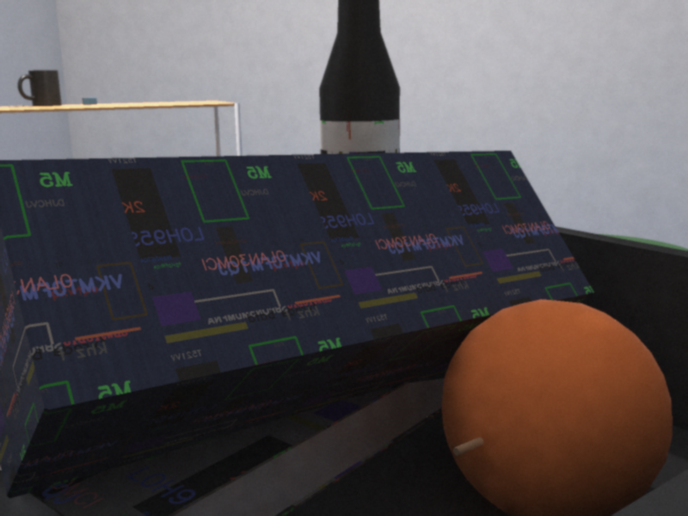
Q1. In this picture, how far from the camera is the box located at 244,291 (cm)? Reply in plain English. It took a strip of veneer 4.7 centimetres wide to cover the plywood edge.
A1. Close to 20.1 centimetres.

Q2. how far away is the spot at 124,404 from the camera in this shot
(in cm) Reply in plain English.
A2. The camera is 17.6 centimetres from the spot at 124,404.

